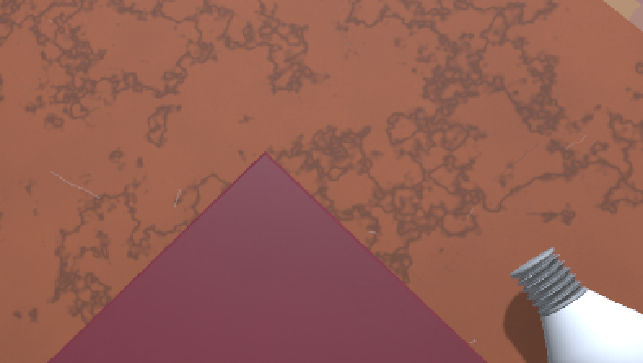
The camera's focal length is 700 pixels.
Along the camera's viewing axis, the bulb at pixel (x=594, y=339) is 19.3 cm out.
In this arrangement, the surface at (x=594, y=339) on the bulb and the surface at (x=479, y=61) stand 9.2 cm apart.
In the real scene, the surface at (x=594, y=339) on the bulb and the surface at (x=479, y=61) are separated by 9.2 cm, point to point.
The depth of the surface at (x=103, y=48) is 23.8 cm.
